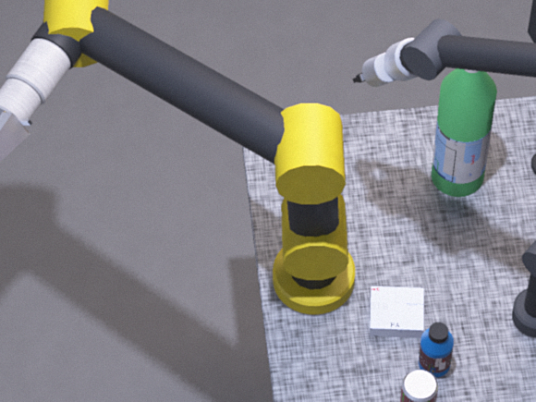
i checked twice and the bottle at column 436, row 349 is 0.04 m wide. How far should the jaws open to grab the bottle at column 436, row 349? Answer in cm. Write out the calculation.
True span ≈ 4.0 cm (from the question)
Answer: 4.0 cm
